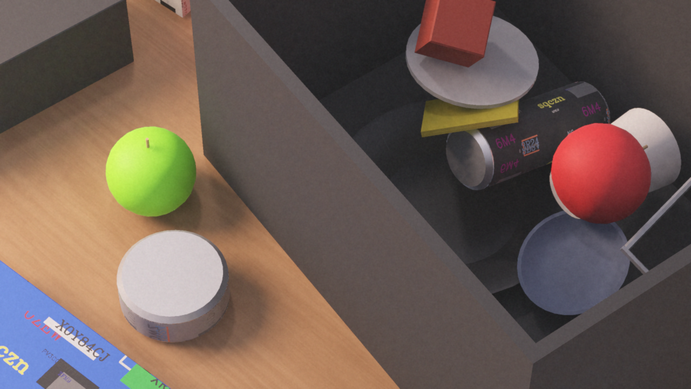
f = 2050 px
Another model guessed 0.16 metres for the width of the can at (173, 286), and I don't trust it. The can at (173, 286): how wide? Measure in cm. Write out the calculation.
Distance ≈ 155.0 cm
Edges: (118, 290), (229, 282)
Size in the image = sqrt((229 - 118)^2 + (290 - 282)^2) = 111 px
True size = distance * size in the image / focal length = 155.0 * 111 / 2050 = 8.4 cm
